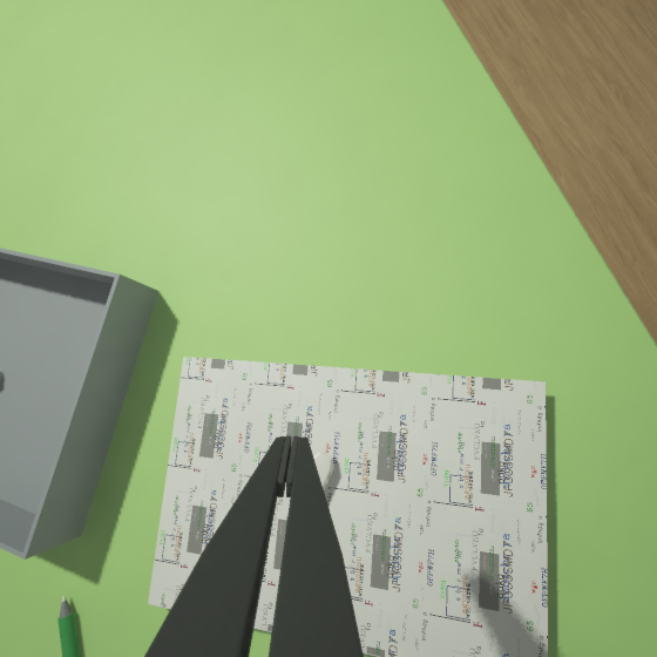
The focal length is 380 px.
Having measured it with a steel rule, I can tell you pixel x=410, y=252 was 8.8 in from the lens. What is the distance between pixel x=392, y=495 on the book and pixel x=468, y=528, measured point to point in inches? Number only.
1.5
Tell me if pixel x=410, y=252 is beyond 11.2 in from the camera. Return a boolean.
False
